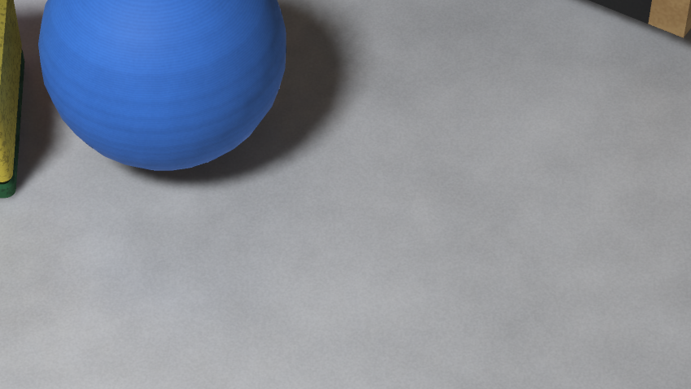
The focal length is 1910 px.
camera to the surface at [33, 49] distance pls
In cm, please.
61.2 centimetres
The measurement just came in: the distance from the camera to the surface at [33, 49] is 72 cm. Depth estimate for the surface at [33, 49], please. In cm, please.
72 centimetres
